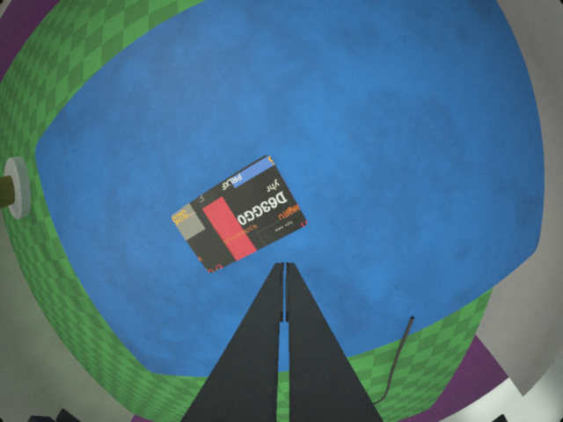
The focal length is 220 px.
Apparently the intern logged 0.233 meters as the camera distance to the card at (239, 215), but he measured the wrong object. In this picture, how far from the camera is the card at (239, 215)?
0.146 meters.
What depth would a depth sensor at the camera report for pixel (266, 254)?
0.153 meters.
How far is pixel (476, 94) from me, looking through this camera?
0.112 meters.
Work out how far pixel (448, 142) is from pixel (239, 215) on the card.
0.167 meters.
